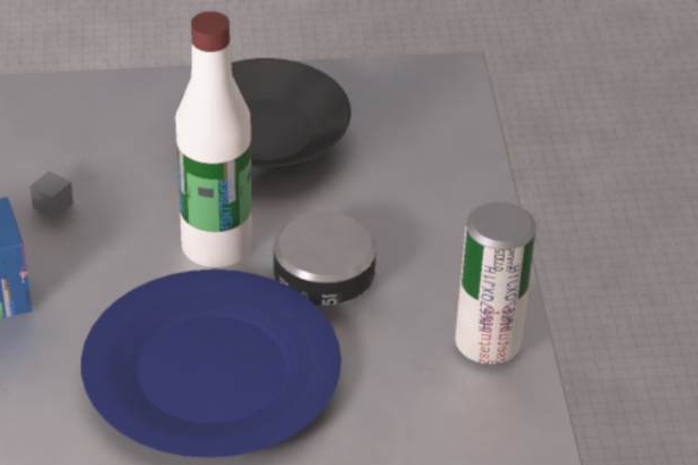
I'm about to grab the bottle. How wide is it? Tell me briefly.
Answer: 0.06 m
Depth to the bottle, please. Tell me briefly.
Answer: About 1.56 m.
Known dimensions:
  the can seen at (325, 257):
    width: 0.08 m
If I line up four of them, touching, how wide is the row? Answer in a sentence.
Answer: That would be 0.32 m.
